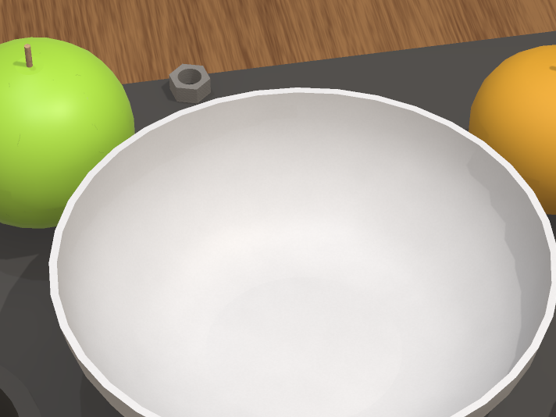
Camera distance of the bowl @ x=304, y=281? 33.8 inches.
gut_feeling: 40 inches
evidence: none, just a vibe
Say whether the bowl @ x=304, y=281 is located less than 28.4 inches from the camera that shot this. No.
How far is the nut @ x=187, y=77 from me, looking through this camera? 37.3 inches.
